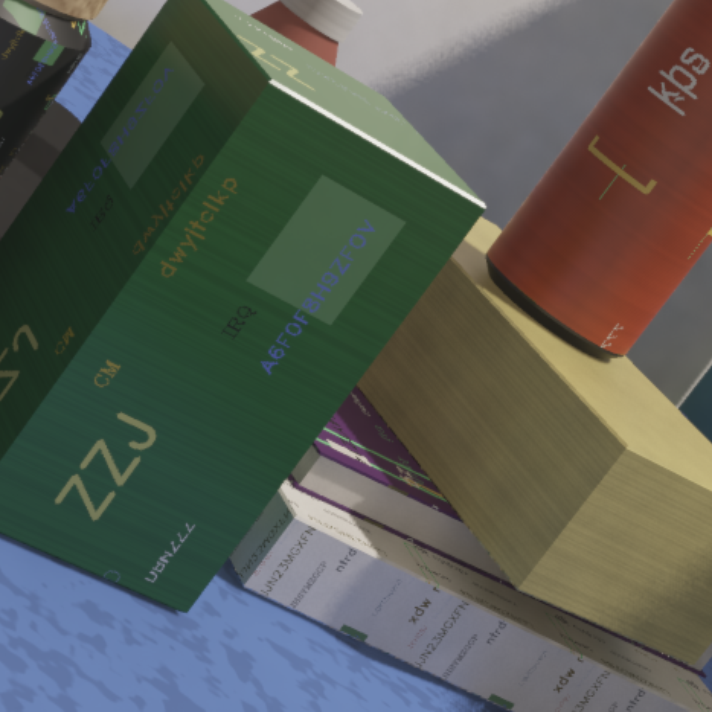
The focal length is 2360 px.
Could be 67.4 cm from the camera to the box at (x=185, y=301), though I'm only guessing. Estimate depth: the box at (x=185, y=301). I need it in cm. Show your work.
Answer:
Actual span: about 14.1 cm
Edge pixels: (22, 541), (346, 75)
Span in pixels = sqrt((346 - 22)^2 + (541 - 75)^2) = 568 px
Distance = focal length * actual span / span in pixels = 2360 * 14.1 / 568 = 58.6 cm
